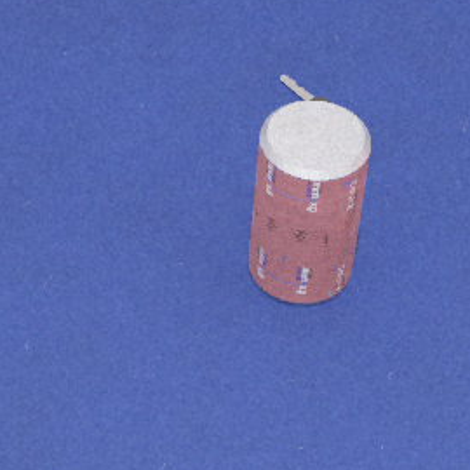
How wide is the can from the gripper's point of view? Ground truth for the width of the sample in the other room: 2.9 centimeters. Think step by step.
Distance from the camera ≈ 112.8 cm
Endpoints: (255, 196), (360, 208)
Size in pixels = √((360 - 255)² + (208 - 196)²) = 106 px
Focal length ≈ 1880 px
Physical size = distance from the camera × size in pixels / focal length = 112.8 × 106 / 1880 = 6.4 cm
